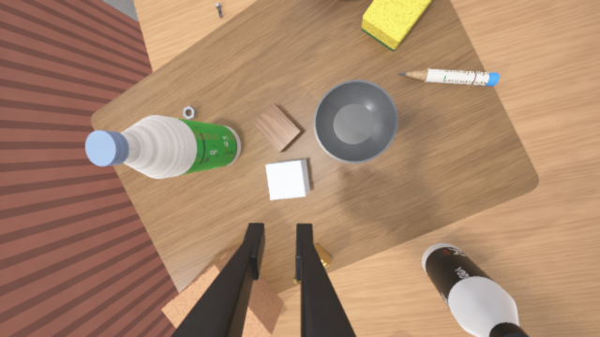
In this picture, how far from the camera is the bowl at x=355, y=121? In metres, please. 0.367 meters or so.
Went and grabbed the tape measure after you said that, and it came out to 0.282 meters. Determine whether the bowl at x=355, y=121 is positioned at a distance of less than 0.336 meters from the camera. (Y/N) Y
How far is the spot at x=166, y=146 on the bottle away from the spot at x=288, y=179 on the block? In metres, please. 0.121 meters
